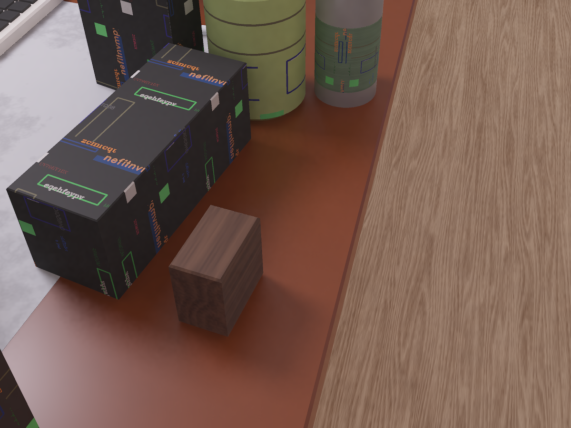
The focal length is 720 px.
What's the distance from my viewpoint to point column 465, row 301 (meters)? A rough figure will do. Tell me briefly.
I'd estimate 1.48 m.

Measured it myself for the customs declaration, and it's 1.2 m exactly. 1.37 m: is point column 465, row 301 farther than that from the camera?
no

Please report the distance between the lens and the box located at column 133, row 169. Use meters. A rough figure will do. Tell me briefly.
That's 0.36 m.

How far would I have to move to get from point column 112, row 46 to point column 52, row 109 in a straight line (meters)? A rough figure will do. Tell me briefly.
I get 0.06 m.

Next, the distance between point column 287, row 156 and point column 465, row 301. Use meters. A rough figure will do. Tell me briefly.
0.82 m

